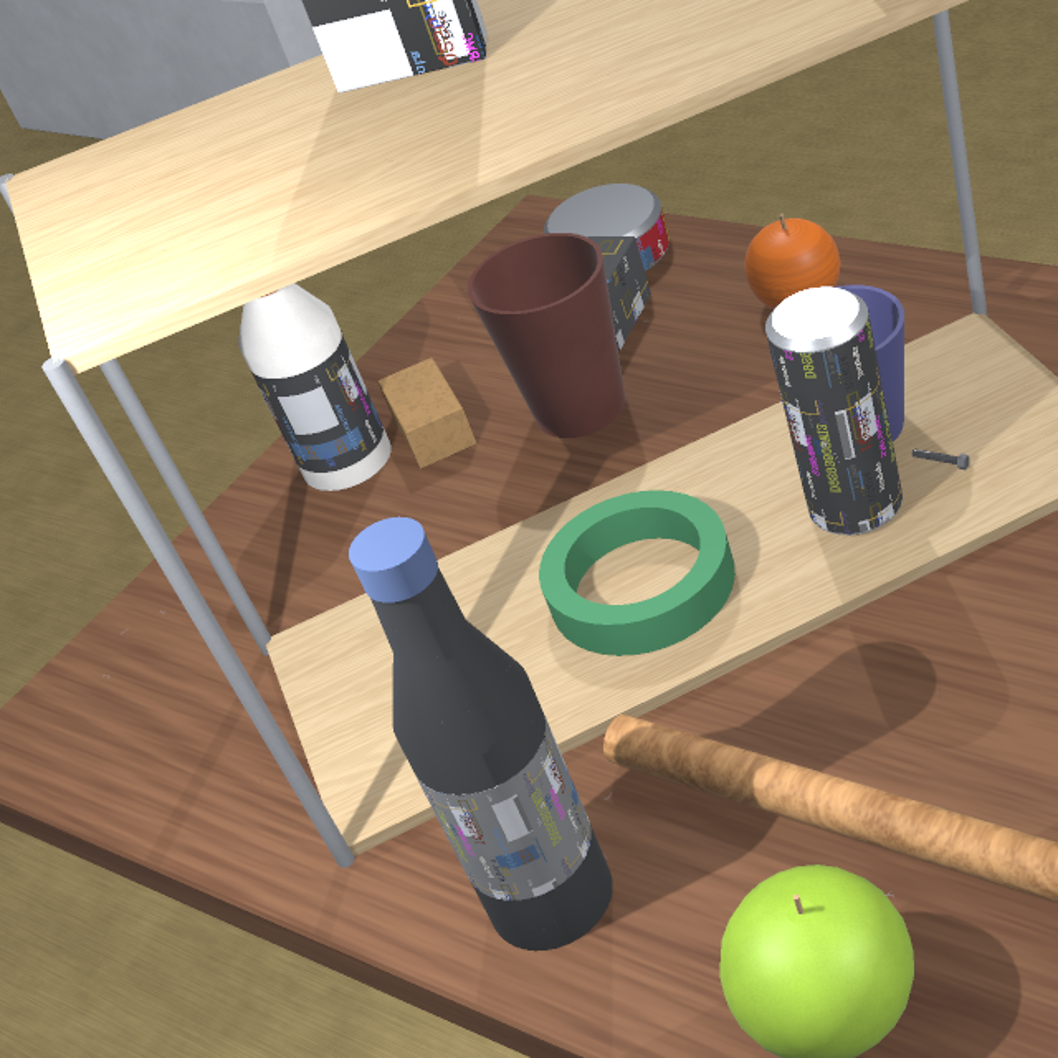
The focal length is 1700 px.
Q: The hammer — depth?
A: around 74.2 cm
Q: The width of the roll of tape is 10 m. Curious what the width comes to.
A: It looks closer to 10.2 cm, so I'd double-check that 10 m.
